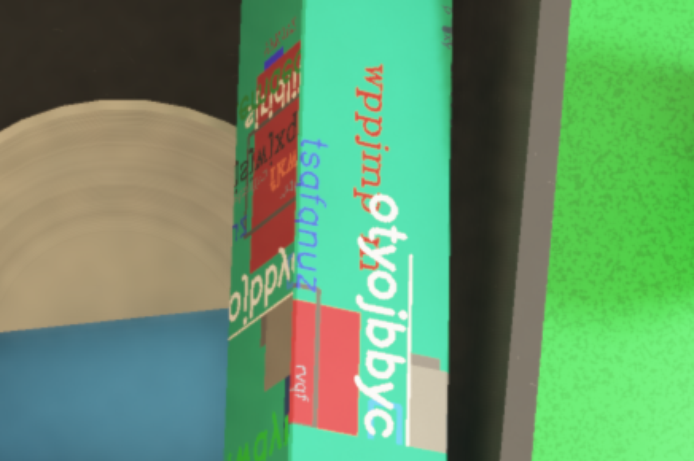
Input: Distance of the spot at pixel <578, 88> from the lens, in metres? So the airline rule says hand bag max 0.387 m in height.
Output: 1.094 m
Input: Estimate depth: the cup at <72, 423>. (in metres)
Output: 0.939 m
